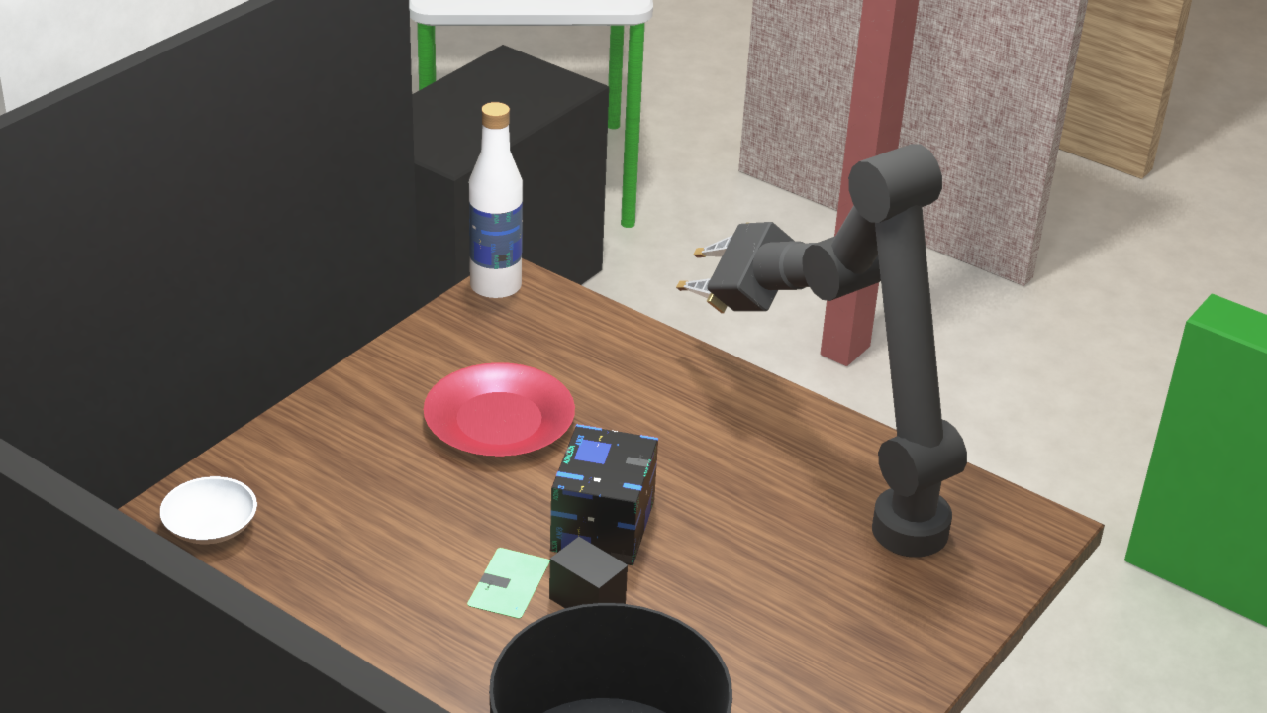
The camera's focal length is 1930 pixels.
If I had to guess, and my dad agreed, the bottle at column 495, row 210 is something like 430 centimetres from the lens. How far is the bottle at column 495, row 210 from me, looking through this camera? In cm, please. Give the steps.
True size ≈ 5.9 cm
Opposite edges: (469, 200), (522, 200)
Size in the image = 522 - 469 = 53 px
Depth = focal length × true size / size in the image = 1930 × 5.9 / 53 = 214.8 cm
